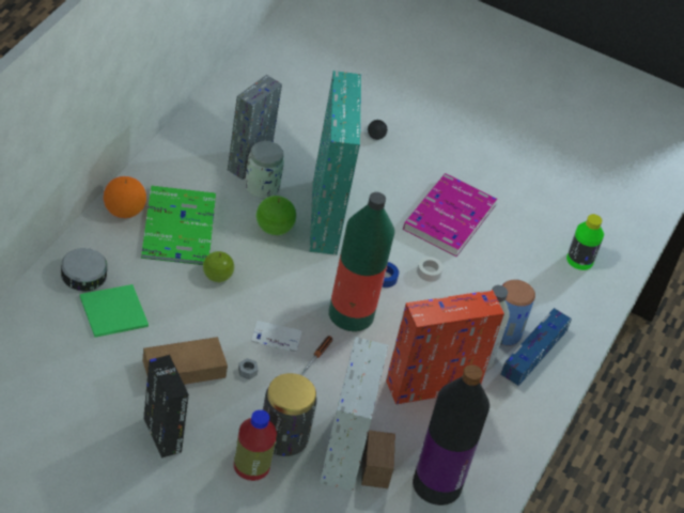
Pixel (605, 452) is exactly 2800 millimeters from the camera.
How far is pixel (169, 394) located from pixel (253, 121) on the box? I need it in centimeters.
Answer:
51cm
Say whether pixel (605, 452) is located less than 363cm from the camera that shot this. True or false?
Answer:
true
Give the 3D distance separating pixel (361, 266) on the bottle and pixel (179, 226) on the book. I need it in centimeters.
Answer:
31cm
